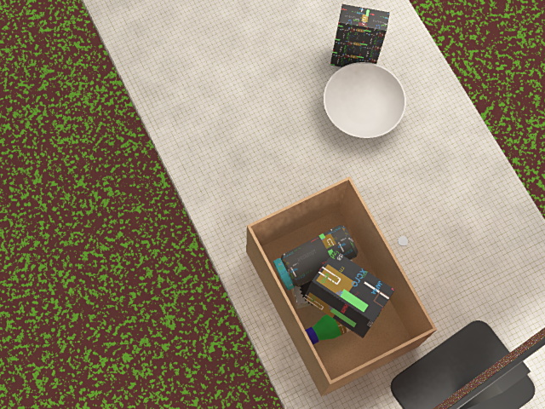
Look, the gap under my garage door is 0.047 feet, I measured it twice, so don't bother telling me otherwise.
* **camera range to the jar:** 5.3 feet
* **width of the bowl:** 0.5 feet
